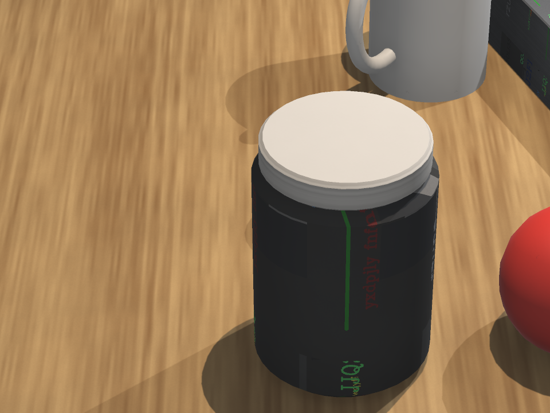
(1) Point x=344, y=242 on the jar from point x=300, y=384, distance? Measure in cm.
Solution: approximately 8.9cm
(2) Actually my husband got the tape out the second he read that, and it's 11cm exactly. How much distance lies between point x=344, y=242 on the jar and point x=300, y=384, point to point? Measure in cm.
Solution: 11cm
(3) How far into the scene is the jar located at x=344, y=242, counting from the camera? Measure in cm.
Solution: approximately 96.2cm
